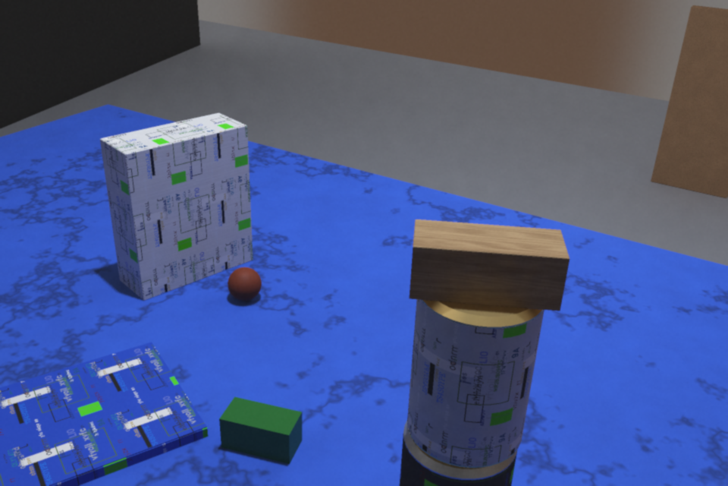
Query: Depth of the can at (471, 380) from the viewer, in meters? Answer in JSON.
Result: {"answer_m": 0.412}
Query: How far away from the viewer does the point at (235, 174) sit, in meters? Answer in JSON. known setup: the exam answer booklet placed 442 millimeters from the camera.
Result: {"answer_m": 0.892}
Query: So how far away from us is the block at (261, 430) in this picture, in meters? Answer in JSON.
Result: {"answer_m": 0.634}
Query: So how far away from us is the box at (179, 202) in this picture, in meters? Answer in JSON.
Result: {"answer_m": 0.851}
